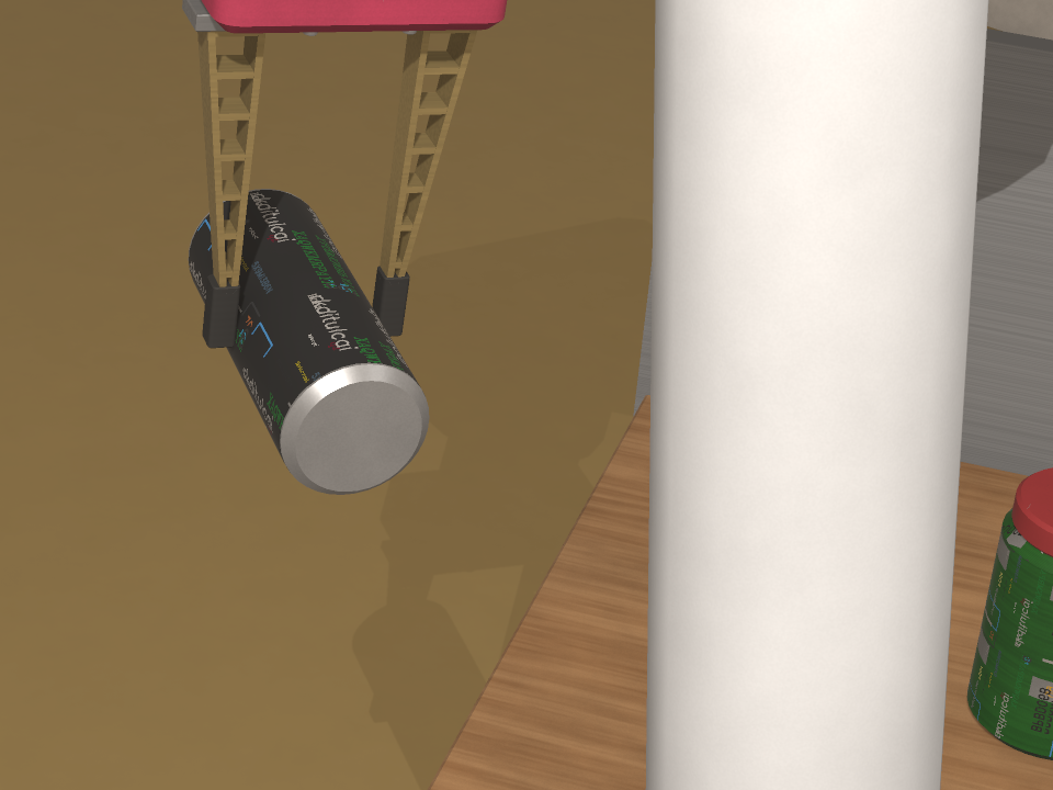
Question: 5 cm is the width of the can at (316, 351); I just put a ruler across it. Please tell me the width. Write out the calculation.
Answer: Actual span ~ 5.0 cm (your figure)
No estimate is needed, so the answer is 5.0 cm.
